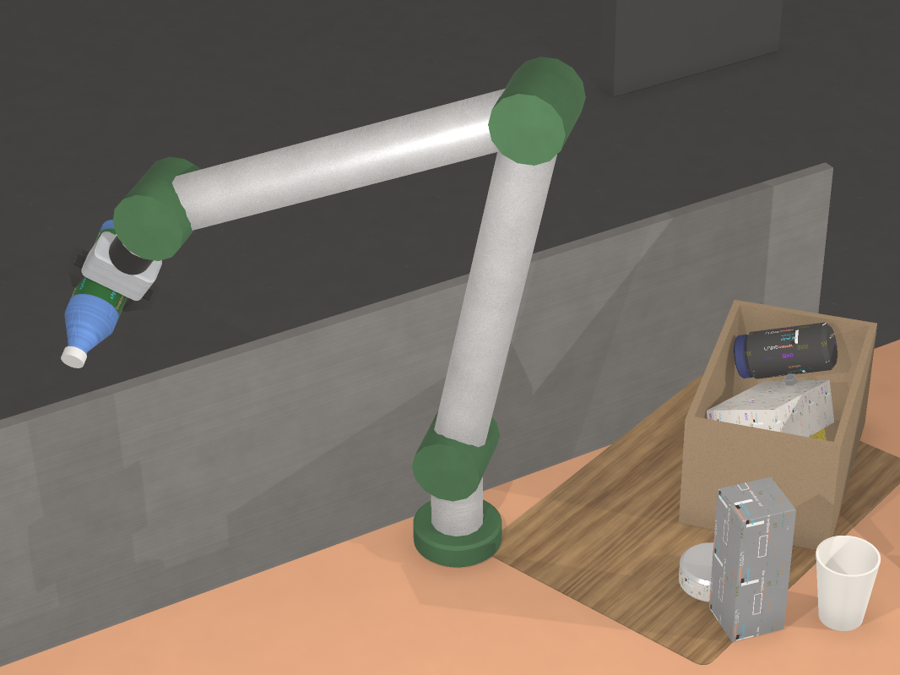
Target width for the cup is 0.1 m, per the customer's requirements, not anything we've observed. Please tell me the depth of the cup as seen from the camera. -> approx. 2.45 m
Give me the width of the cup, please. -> approx. 0.07 m
